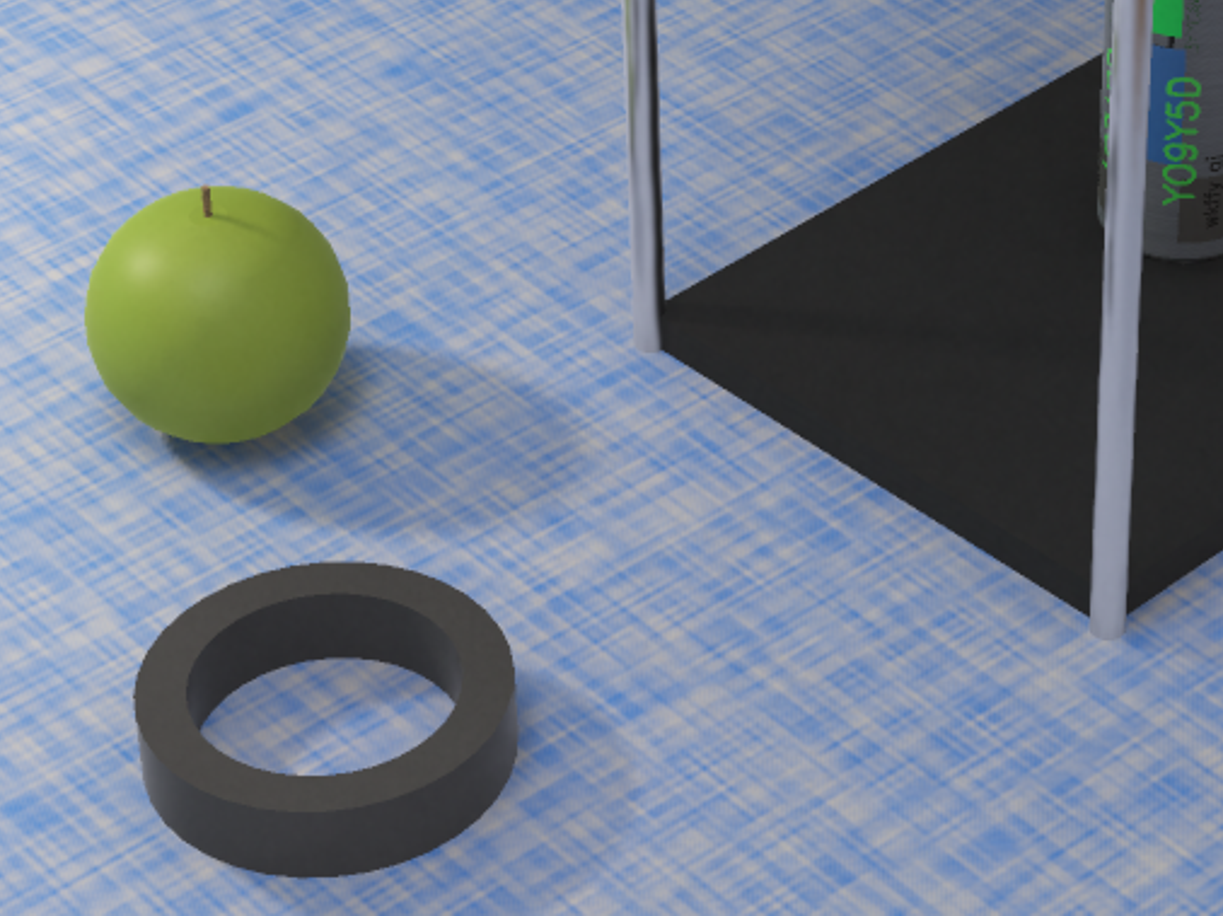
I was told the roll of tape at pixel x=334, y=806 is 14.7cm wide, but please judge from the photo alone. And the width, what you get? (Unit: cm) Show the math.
Depth ≈ 121.2 cm
Opposite edges: (137, 738), (515, 701)
Apparent size = √((515 − 137)² + (738 − 701)²) = 380 px
Focal length ≈ 4440 px
True size = depth × apparent size ÷ focal length = 121.2 × 380 ÷ 4440 = 10.4 cm
